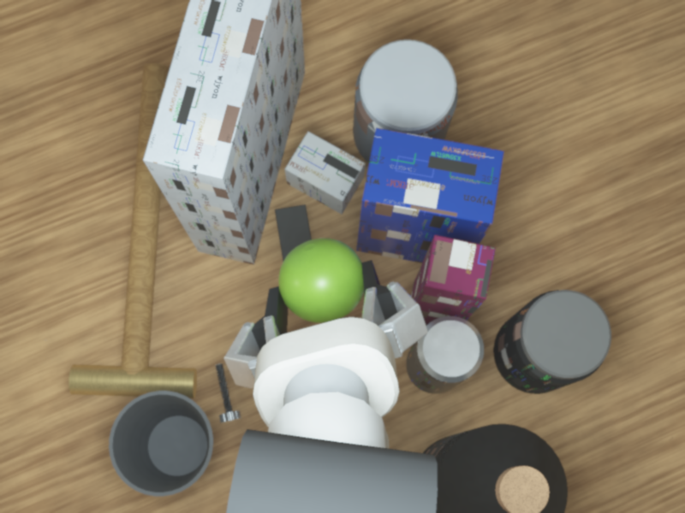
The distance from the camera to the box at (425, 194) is 793mm.
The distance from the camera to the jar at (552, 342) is 818mm.
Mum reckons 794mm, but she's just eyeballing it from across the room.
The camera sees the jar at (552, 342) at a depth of 818mm.
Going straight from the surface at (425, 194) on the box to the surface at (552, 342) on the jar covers 156mm.
